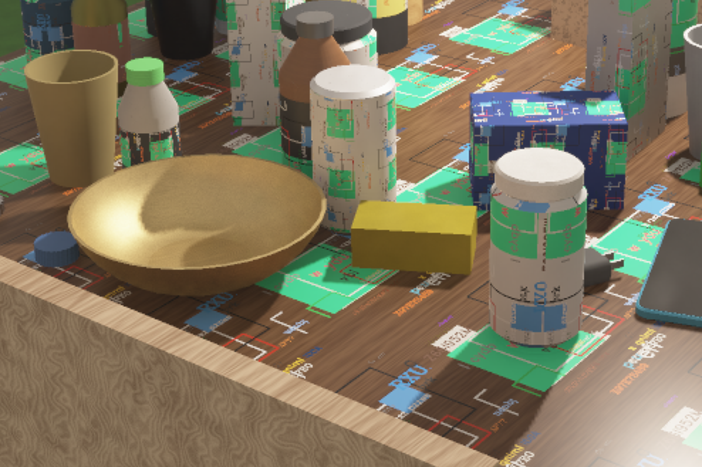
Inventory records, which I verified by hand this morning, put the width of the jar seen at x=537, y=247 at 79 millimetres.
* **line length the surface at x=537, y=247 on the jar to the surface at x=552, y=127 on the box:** 279 millimetres
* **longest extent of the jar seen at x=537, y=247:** 172 millimetres
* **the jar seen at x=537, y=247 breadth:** 79 millimetres
